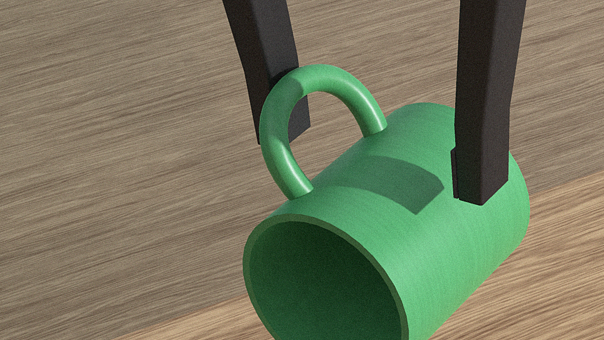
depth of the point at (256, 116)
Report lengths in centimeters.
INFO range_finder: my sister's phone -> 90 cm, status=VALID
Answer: 62.3
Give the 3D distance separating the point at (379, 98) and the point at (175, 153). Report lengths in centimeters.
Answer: 35.4
